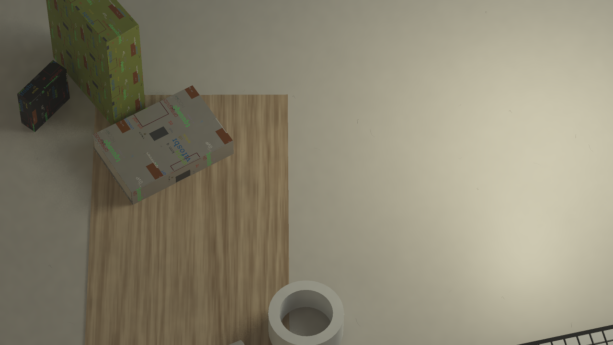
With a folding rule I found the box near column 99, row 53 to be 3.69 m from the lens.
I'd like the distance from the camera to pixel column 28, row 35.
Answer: Around 3.92 m
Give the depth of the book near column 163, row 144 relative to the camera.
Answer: Around 3.76 m
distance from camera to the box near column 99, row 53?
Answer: 3.69 m
